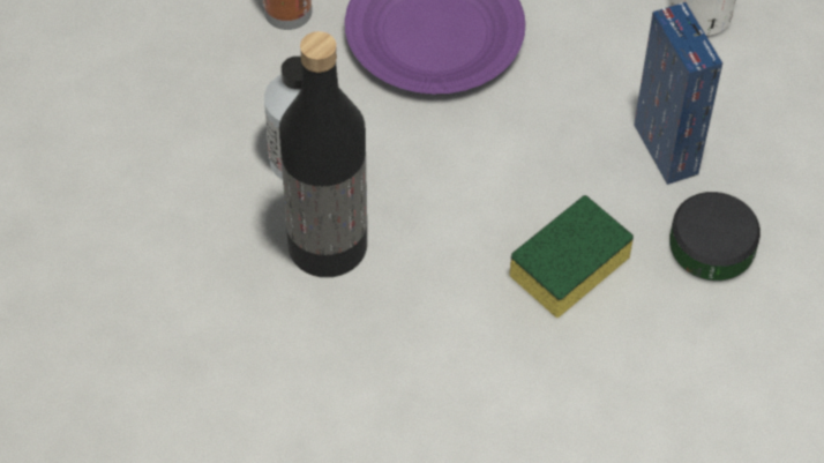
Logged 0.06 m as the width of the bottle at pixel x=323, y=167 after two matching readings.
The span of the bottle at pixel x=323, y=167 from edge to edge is 0.06 m.
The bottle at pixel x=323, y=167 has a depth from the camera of 1.34 m.
